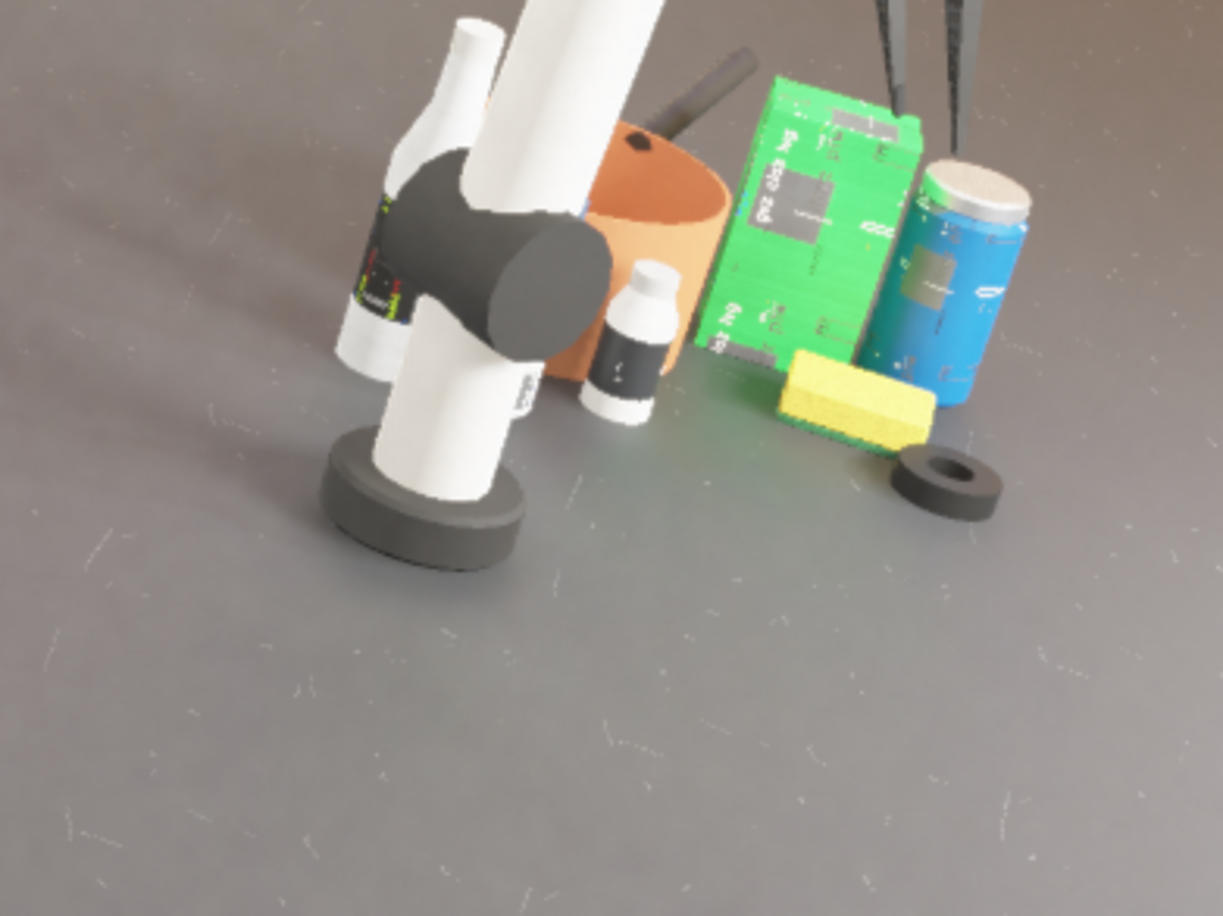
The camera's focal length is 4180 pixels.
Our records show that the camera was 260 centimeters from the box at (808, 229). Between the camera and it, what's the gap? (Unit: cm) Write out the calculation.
Depth: about 260.0 cm (from the question)
No estimate is needed, so the answer is 260.0 cm.
